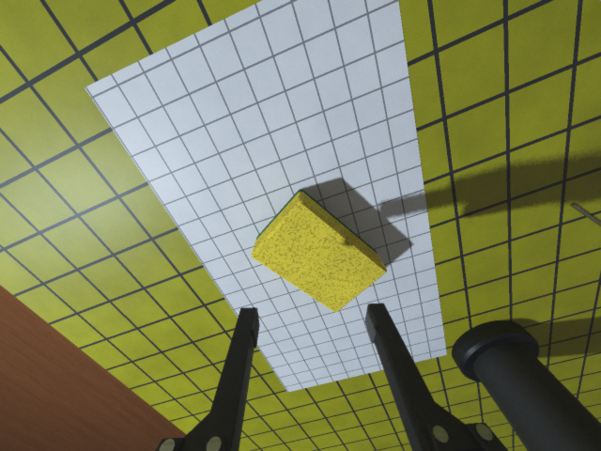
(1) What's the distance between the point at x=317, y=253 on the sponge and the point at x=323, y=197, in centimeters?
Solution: 5
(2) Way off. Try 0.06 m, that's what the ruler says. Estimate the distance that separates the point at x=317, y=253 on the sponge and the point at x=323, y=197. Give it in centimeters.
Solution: 6
